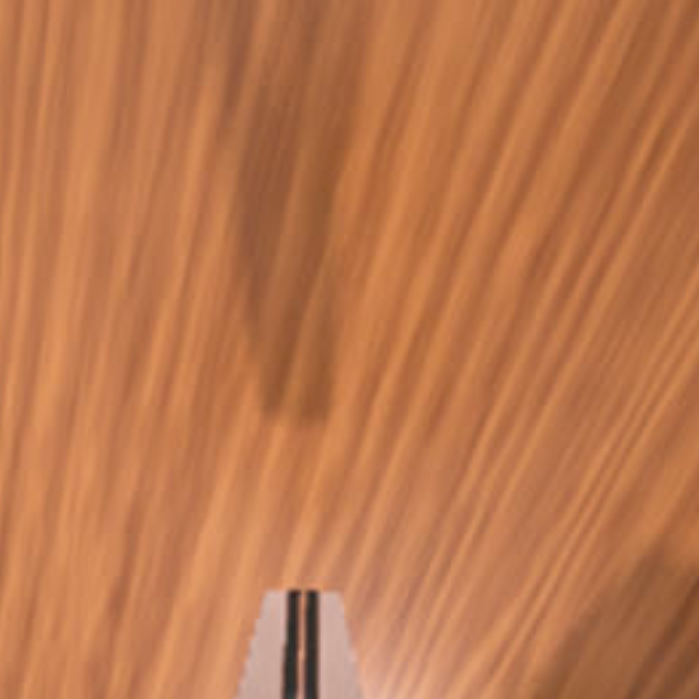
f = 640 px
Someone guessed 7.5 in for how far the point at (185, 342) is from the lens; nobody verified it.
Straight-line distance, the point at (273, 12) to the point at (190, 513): 3.1 in.
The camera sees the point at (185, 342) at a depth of 4 in.
